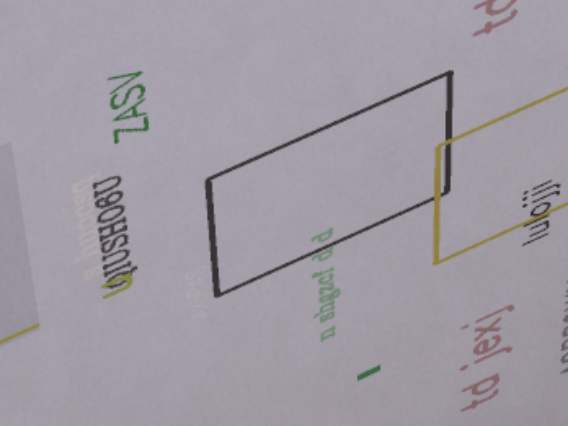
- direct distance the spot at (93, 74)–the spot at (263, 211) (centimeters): 7
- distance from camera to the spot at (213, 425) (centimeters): 73
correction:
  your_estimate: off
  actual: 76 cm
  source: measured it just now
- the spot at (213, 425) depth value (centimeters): 76
